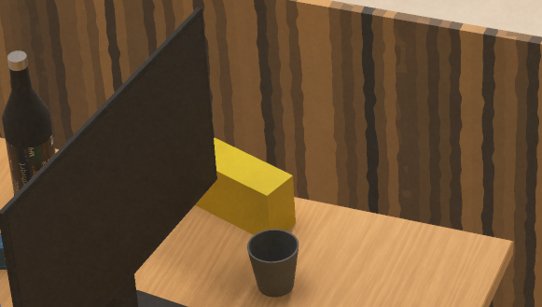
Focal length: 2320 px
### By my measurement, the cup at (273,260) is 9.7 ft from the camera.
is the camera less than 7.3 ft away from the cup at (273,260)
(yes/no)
no

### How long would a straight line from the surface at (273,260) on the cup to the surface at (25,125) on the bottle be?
Straight-line distance, the surface at (273,260) on the cup to the surface at (25,125) on the bottle: 1.2 ft.

